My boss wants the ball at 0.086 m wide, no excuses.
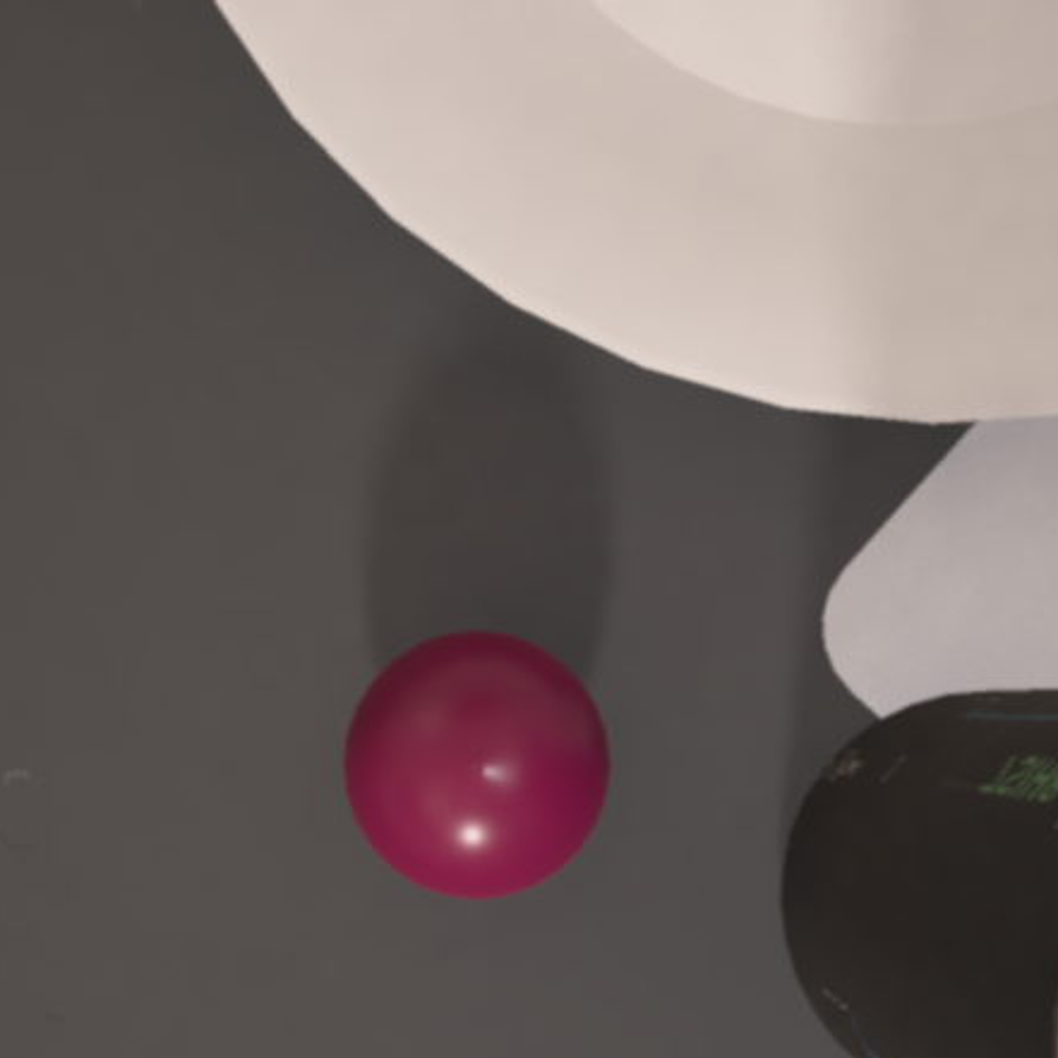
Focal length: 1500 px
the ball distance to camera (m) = 0.205
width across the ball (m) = 0.038
